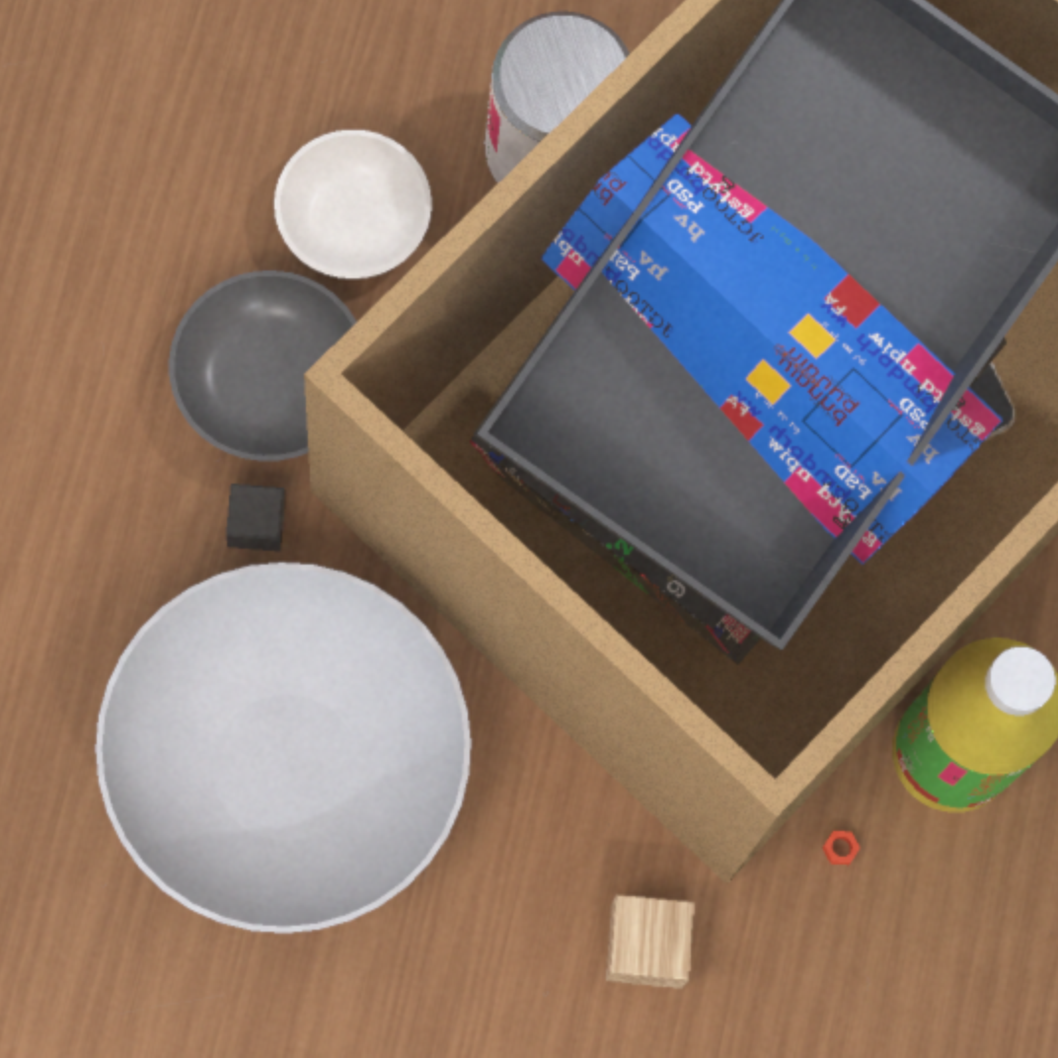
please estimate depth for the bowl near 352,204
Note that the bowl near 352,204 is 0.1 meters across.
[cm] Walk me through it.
True size = 10.0 cm (from the question)
Endpoints: (275, 204), (431, 204)
Size in the image = 431 − 275 = 156 px
Focal length ≈ 3400 px
Distance from the camera = focal length × true size ÷ size in the image = 3400 × 10.0 ÷ 156 = 217.9 cm
